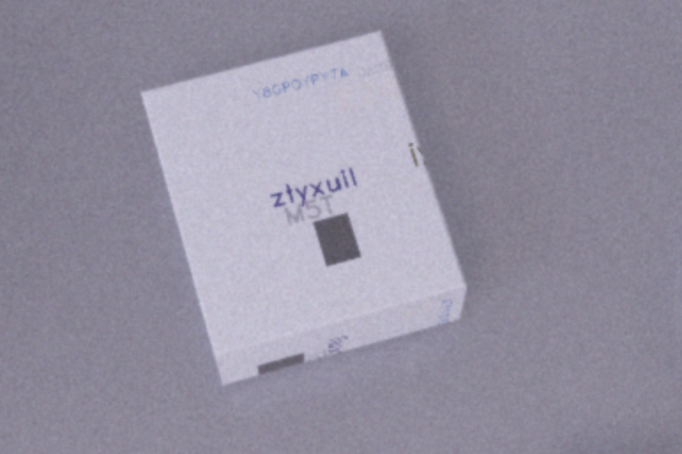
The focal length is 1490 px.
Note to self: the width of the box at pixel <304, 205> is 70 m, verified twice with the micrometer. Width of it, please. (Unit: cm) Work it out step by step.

70 m can't be right, so I'll go by the picture.
Depth ~ 40.8 cm
Edge pixels: (181, 238), (427, 170)
Span in pixels = sqrt((427 - 181)**2 + (238 - 170)**2) = 255 px
Real span = depth * span in pixels / focal length = 40.8 * 255 / 1490 = 7.0 cm
